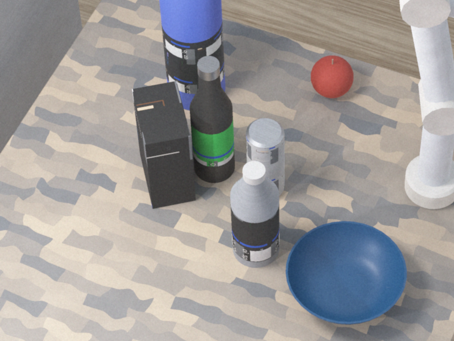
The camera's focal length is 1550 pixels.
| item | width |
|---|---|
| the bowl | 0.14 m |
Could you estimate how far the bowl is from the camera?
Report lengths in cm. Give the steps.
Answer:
Real size = 14.0 cm (given)
Endpoints: (285, 270), (406, 275)
Apparent size = √((406 − 285)² + (275 − 270)²) = 121 px
Distance = focal length × real size / apparent size = 1550 × 14.0 / 121 = 179.3 cm
